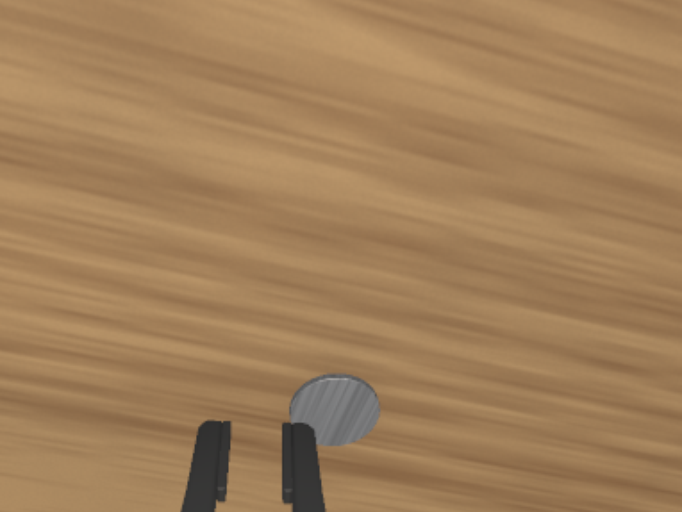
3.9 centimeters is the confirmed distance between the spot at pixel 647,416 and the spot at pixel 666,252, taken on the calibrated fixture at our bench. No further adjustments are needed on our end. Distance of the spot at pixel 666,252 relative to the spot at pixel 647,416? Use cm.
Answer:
3.9cm
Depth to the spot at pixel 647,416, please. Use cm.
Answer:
~13.8cm
